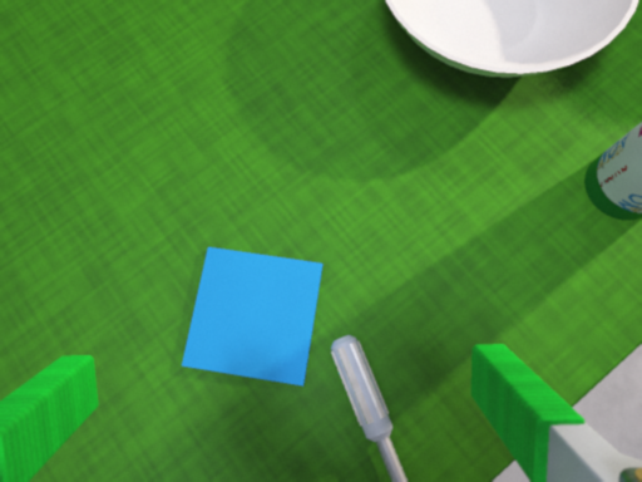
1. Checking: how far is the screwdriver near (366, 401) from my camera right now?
Approximately 24.4 centimetres.
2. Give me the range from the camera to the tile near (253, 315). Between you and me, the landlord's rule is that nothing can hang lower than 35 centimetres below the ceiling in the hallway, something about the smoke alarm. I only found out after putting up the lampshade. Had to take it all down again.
I'd estimate 27 centimetres.
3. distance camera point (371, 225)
It's roughly 28.5 centimetres from the lens.
